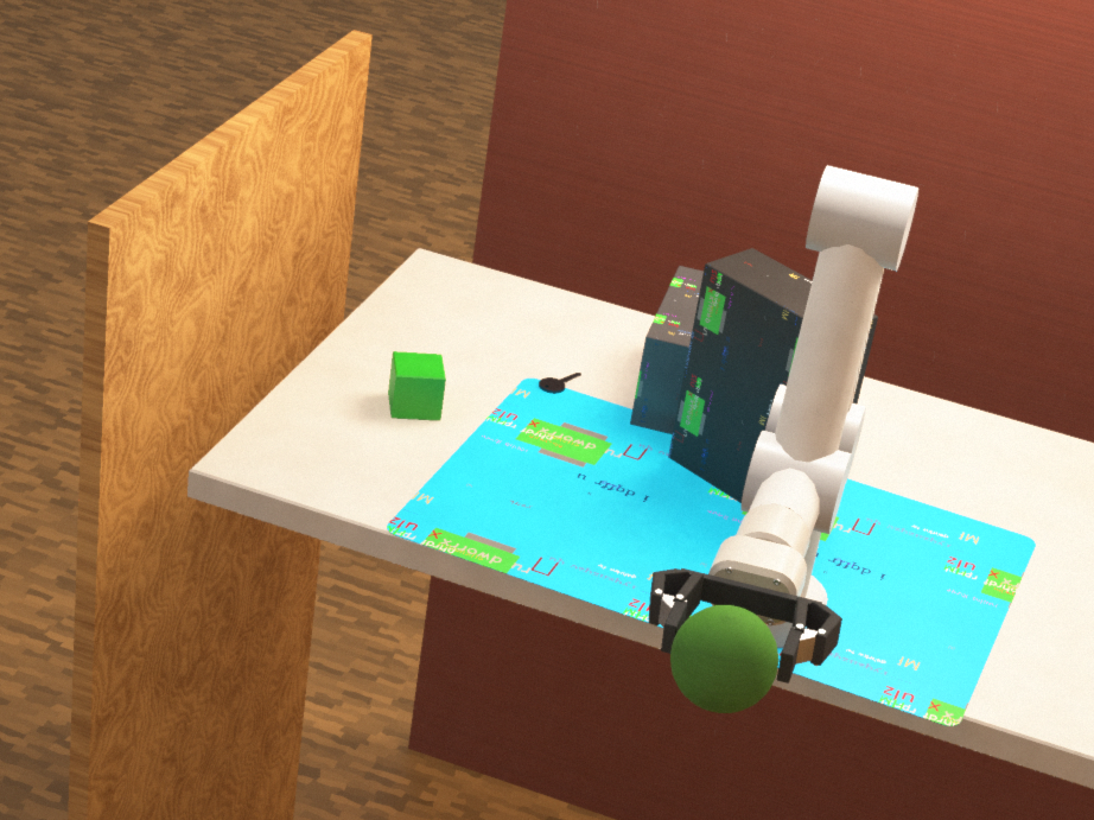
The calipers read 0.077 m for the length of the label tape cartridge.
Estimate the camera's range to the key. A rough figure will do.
2.1 m.
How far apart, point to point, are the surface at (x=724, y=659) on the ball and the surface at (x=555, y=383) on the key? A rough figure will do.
0.7 m.
